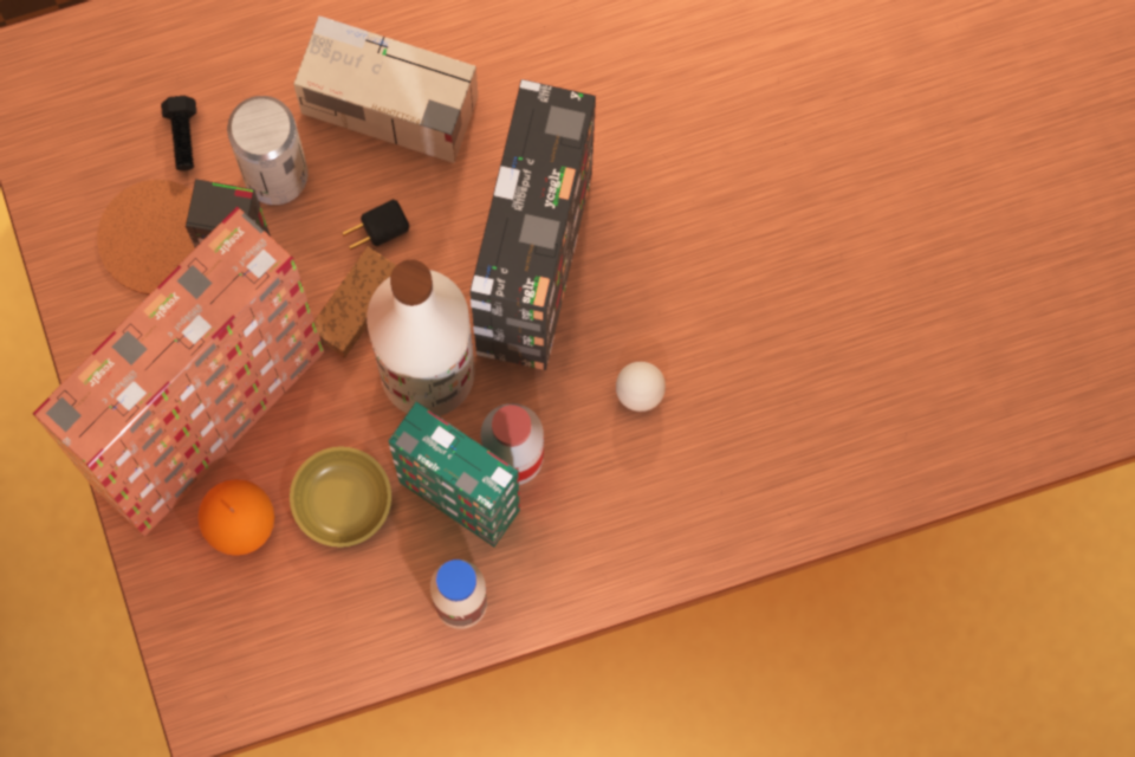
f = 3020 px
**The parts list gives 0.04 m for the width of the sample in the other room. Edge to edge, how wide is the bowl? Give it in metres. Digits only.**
0.08

